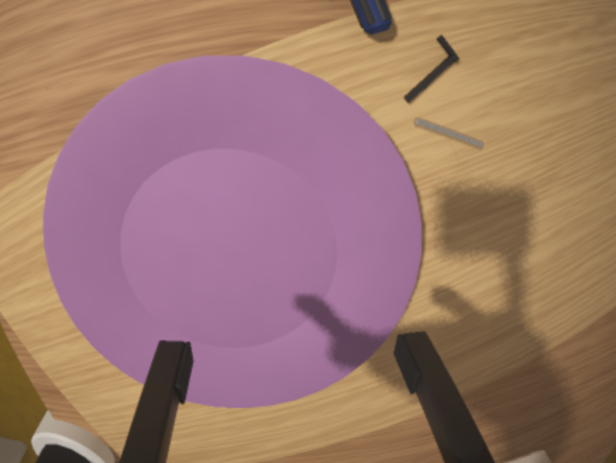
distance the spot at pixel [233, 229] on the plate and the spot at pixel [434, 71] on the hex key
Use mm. 149 millimetres.
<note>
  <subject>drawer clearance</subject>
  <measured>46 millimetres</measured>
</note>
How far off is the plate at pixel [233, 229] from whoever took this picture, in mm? 211 millimetres.
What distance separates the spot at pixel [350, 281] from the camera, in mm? 228 millimetres.
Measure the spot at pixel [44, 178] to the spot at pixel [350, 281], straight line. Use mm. 205 millimetres.
